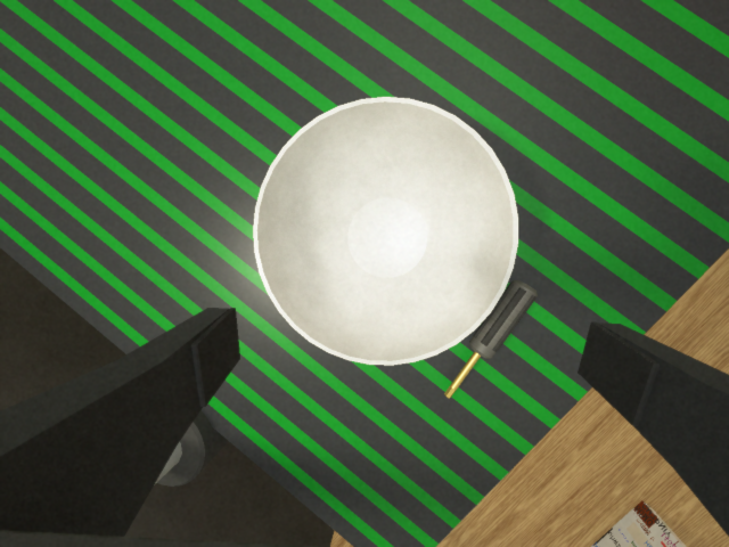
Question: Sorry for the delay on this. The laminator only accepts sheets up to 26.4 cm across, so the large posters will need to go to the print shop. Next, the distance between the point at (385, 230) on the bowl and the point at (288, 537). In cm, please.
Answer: roughly 56.9 cm

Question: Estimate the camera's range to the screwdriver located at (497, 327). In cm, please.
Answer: roughly 26.6 cm

